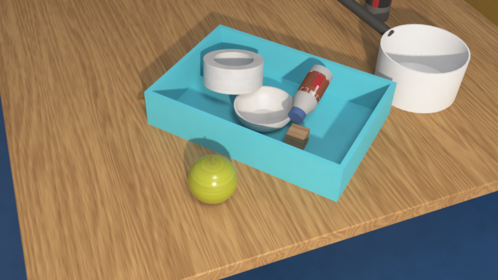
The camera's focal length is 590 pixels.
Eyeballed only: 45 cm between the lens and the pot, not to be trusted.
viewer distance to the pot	124.5 cm
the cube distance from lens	103 cm
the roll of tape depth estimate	106.4 cm
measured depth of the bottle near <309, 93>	104.4 cm
